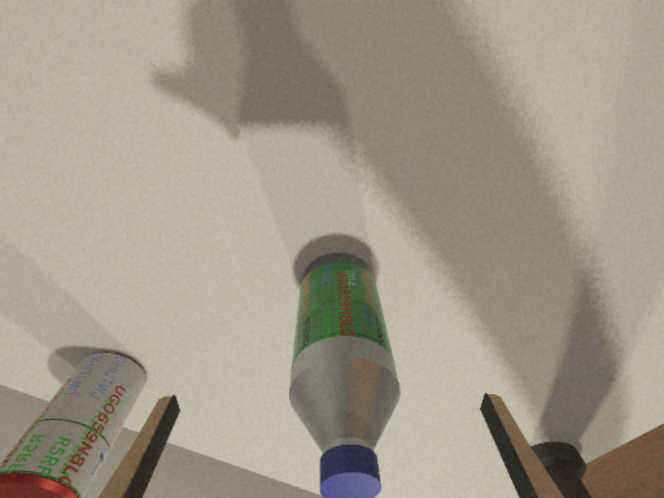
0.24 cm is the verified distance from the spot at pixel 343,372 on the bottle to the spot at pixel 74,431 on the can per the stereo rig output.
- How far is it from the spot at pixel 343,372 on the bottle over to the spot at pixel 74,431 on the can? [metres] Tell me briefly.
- Roughly 0.245 m. The 0.24 cm figure must have the wrong number or unit.
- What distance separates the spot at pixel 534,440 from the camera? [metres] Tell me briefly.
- 0.438 m.
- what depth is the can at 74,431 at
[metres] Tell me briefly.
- I'd estimate 0.274 m.
